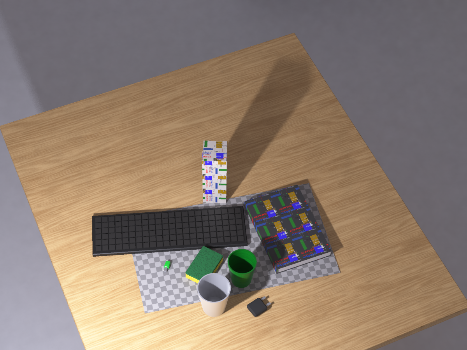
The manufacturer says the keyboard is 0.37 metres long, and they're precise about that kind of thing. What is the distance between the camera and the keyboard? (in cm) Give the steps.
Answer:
Real size ≈ 37.0 cm (from the question)
Opposite edges: (92, 236), (245, 225)
Size in pixels = √((245 - 92)² + (236 - 225)²) = 153 px
Focal length ≈ 990 px
Distance from the camera = focal length · real size / size in pixels = 990 · 37.0 / 153 = 239.4 cm
